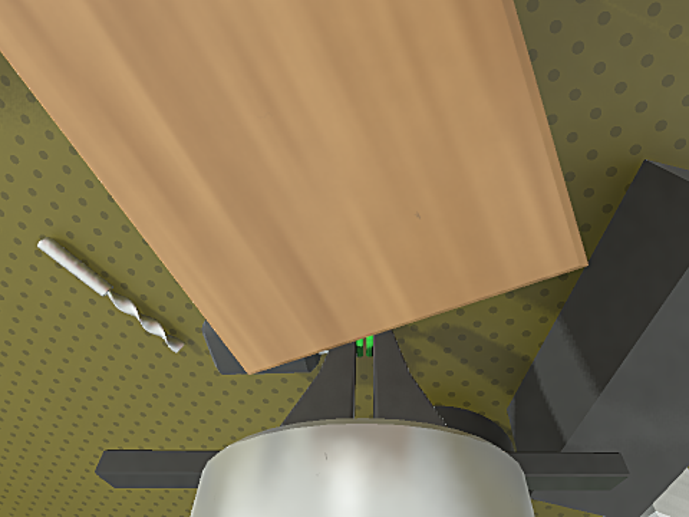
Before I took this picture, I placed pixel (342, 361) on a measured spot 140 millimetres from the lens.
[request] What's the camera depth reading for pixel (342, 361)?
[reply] 140 millimetres, as you mentioned.
